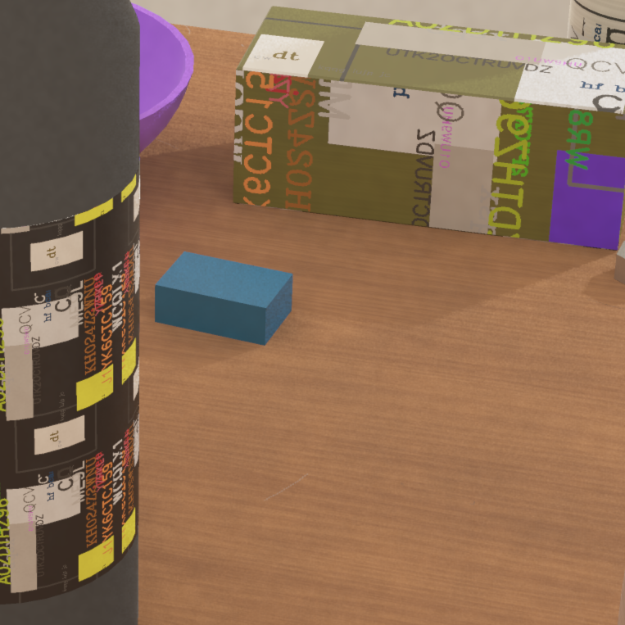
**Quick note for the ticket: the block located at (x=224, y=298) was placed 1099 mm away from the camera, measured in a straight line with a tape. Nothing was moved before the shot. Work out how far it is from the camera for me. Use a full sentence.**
The camera sees the block located at (x=224, y=298) at a depth of 1099 mm.

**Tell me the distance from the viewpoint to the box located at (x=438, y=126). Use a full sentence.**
Along the camera's viewing axis, the box located at (x=438, y=126) is 1177 mm out.

